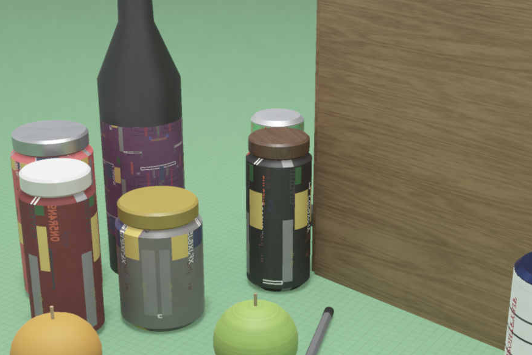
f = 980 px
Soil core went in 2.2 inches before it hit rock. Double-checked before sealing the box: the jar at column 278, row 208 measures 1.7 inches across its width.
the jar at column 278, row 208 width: 1.7 inches.
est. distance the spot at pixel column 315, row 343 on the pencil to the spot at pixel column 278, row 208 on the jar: 3.9 inches.
